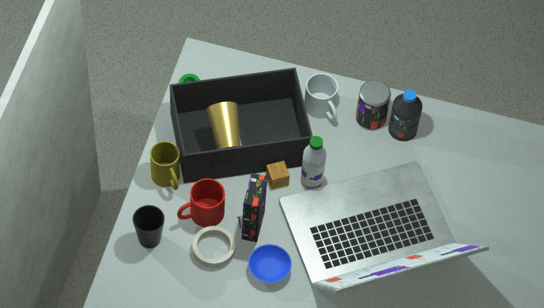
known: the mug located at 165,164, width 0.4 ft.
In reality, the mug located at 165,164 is 0.4 ft wide.
